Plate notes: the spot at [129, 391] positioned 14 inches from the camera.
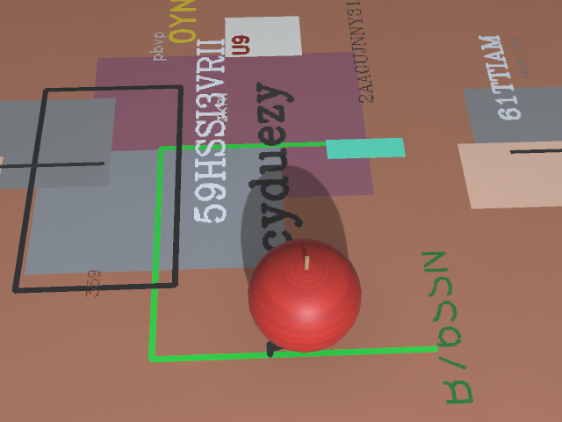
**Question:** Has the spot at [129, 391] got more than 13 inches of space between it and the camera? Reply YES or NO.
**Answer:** YES

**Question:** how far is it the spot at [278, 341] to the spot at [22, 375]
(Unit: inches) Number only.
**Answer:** 4

